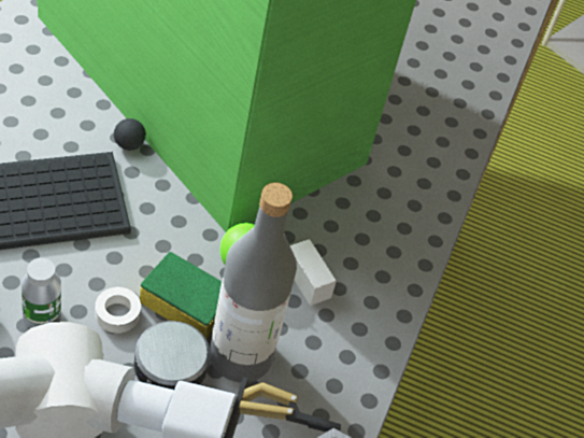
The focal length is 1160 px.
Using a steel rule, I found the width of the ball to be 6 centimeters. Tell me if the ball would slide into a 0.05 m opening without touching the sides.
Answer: No.
